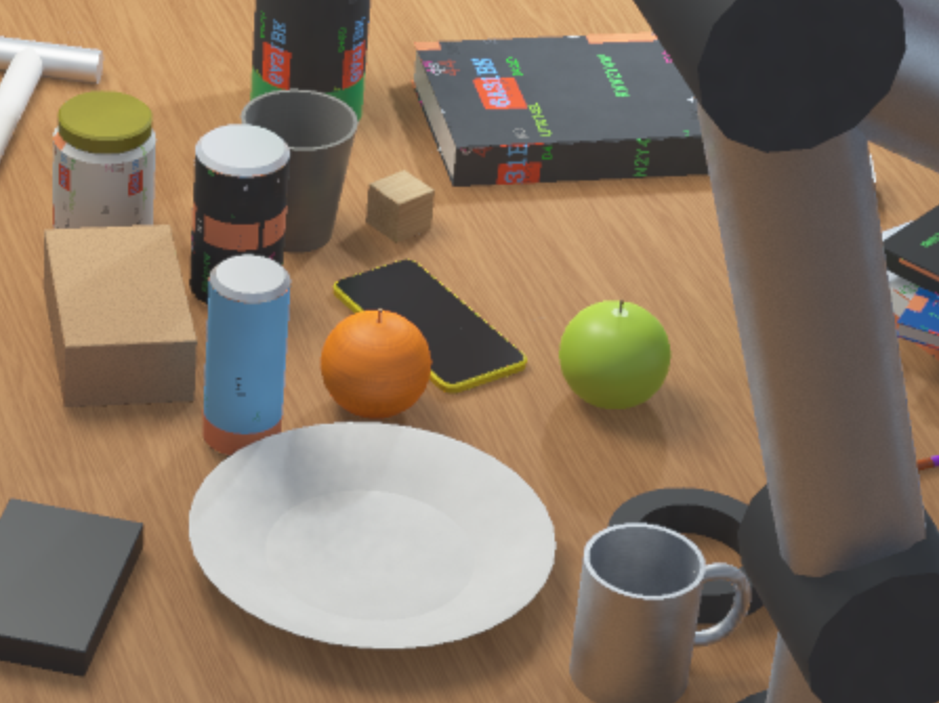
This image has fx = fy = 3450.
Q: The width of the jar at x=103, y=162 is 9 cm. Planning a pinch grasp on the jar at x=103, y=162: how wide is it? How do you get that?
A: Real span = 9.0 cm (your figure)
Answer: 9.0 cm
